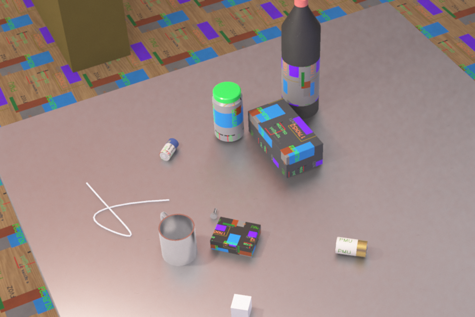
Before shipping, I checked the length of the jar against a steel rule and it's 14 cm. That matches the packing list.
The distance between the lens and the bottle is 204 cm.
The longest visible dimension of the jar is 14 cm.
